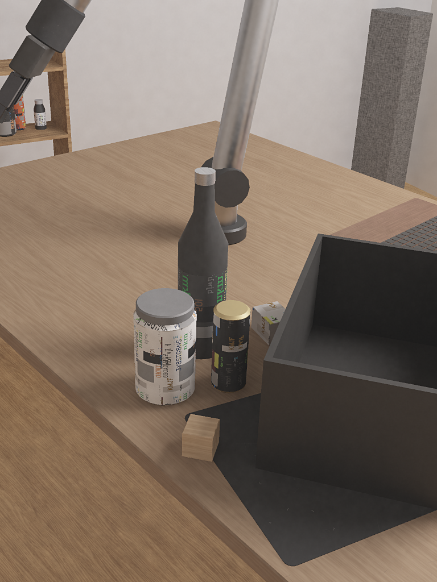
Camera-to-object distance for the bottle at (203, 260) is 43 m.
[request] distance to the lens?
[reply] That 43 m doesn't fit this picture. I'd estimate 42.6 inches.
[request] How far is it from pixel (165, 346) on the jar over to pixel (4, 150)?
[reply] About 97.6 inches.
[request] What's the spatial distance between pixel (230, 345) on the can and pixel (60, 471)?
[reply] Roughly 54.4 inches in a straight line.
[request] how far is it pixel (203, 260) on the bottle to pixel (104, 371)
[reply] About 9.2 inches, straight-line.
